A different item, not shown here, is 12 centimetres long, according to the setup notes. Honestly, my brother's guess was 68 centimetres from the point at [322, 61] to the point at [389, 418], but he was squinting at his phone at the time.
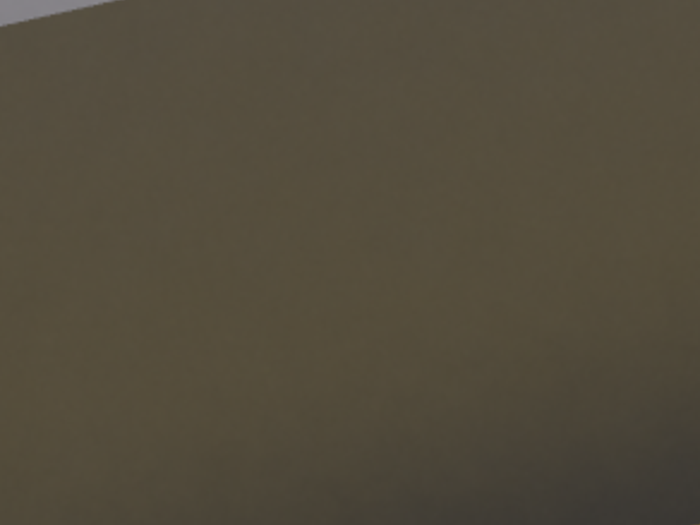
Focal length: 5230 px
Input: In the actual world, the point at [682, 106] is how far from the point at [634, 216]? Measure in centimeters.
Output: Around 1.3cm
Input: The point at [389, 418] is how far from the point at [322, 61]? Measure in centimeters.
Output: Around 4.2cm
